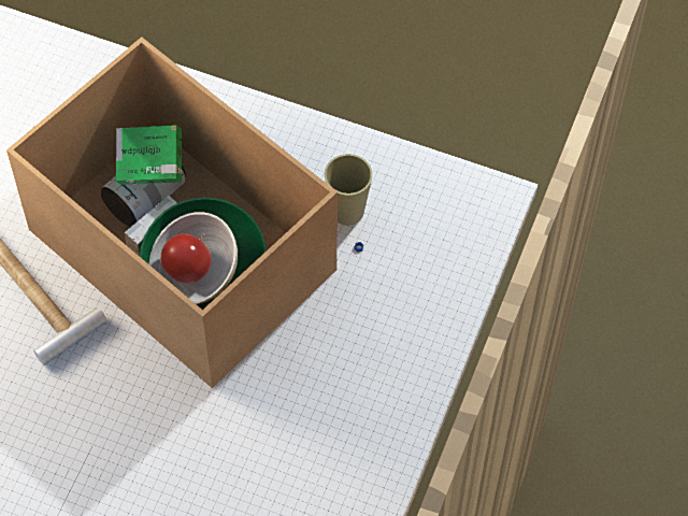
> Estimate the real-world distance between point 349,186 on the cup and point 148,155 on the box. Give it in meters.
0.3
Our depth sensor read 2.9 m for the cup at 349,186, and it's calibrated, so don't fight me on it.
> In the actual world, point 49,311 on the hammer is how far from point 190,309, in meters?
0.3
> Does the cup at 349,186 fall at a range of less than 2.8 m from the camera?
nope
